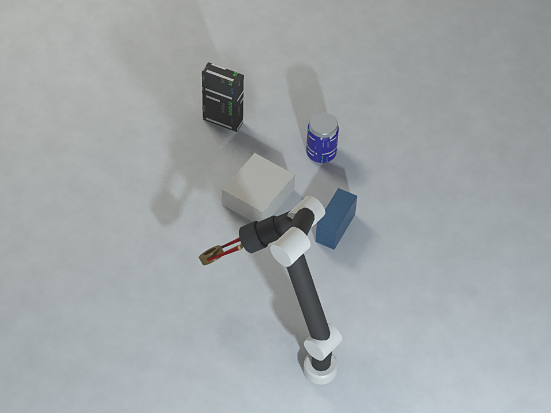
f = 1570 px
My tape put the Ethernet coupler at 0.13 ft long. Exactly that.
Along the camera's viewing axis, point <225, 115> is 12.7 ft out.
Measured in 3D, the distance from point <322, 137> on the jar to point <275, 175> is 0.5 ft.
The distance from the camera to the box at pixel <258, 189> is 12.2 ft.
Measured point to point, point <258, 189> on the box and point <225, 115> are 0.8 ft apart.
